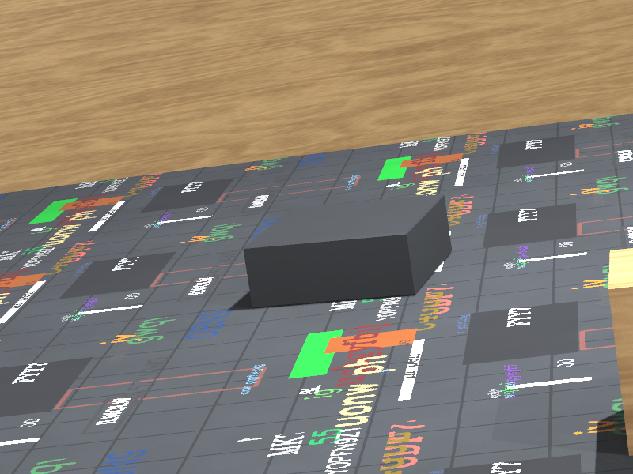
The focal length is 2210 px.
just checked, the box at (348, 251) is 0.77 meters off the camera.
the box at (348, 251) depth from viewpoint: 0.77 meters
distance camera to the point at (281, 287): 0.78 meters
